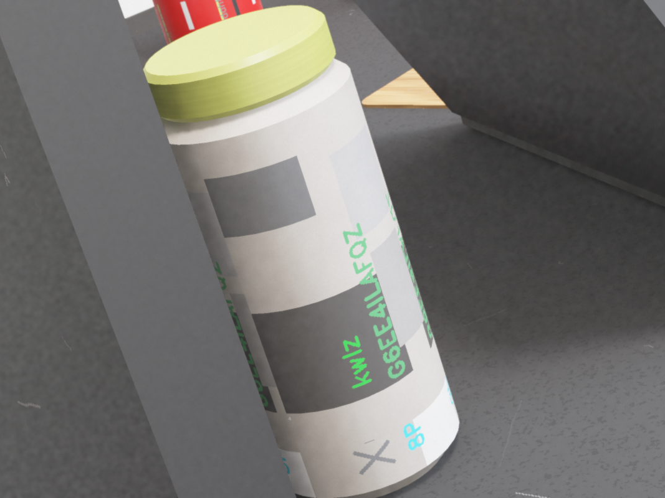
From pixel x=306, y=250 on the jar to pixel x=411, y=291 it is 0.045 m.
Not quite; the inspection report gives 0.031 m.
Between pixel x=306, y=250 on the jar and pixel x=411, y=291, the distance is 0.031 m.
